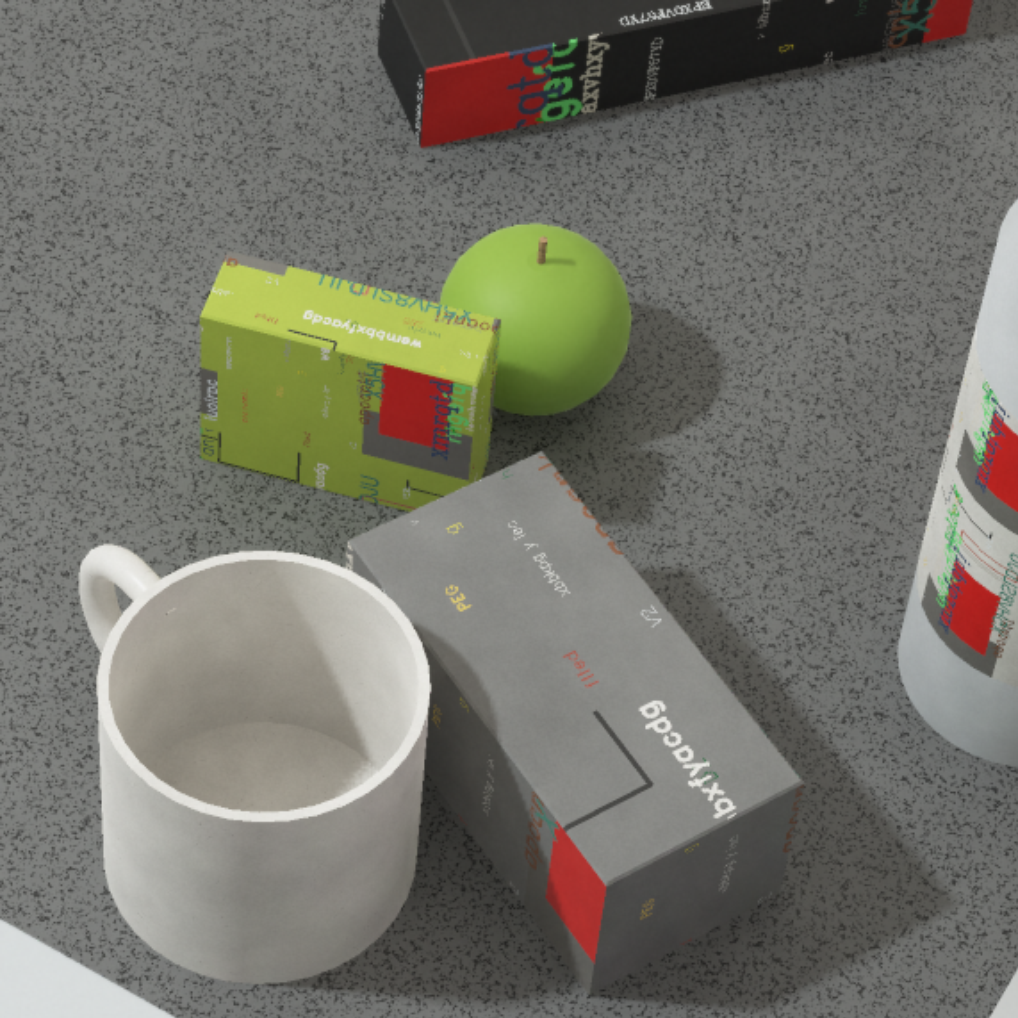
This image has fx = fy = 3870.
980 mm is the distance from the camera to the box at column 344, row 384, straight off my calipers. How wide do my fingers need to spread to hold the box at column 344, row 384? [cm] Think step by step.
Distance = 98.0 cm (as stated)
Endpoints: (200, 351), (491, 424)
Apparent size = √((491 − 200)² + (424 − 351)²) = 300 px
Actual size = distance × apparent size / focal length = 98.0 × 300 / 3870 = 7.6 cm
